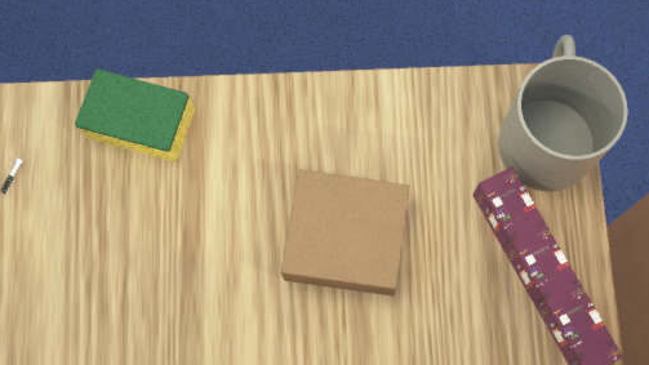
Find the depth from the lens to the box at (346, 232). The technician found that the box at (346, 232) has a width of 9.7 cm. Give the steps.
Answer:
Real span ≈ 9.7 cm (from the question)
Opposite edges: (289, 224), (401, 240)
Span in the image = √((401 - 289)² + (240 - 224)²) = 113 px
Focal length ≈ 810 px
Distance from the camera = focal length × real span / span in the image = 810 × 9.7 / 113 = 69.5 cm
